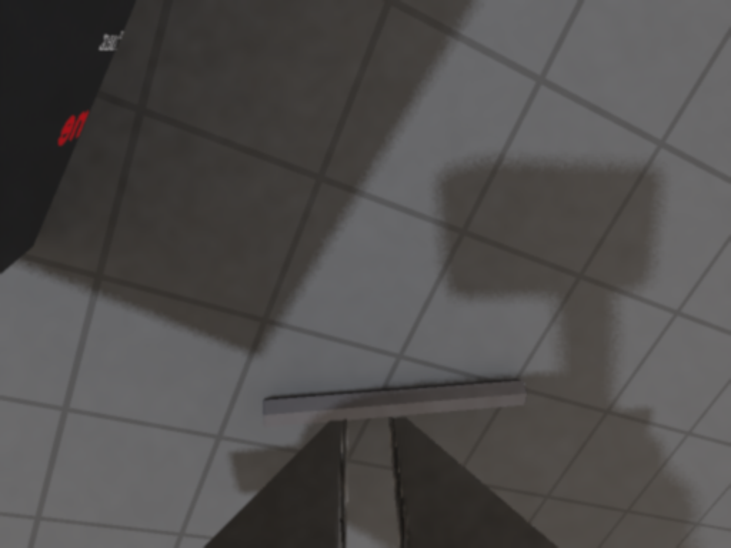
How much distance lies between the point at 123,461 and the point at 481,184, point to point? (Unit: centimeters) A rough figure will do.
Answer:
11
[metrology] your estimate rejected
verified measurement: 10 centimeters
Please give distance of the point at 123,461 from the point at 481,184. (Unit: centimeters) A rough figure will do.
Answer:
10
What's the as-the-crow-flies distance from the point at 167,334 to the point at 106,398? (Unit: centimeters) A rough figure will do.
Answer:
2
